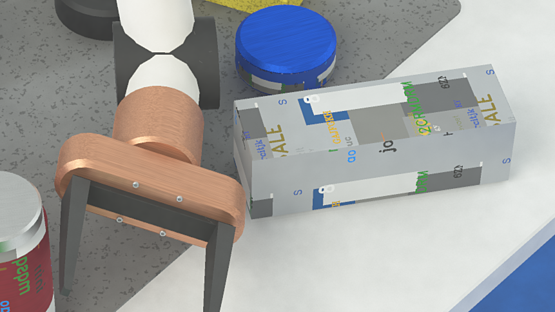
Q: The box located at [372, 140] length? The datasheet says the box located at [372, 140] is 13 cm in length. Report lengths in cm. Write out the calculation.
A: Physical size: about 13.0 cm, as given
No estimate is needed, so the answer is 13.0 cm.
